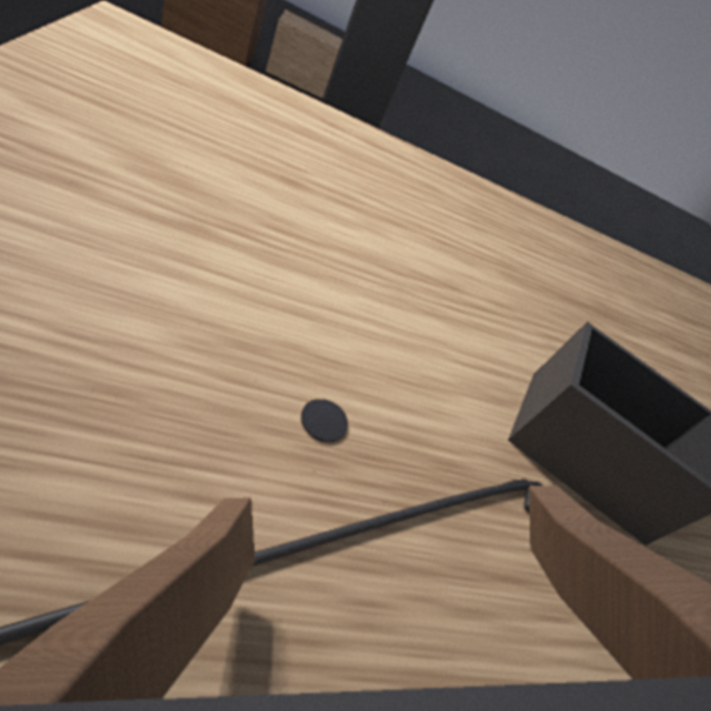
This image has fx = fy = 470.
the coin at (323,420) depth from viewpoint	234 mm
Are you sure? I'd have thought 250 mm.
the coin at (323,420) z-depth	234 mm
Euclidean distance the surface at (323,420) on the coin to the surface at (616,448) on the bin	158 mm
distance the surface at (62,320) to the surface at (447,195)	388 mm
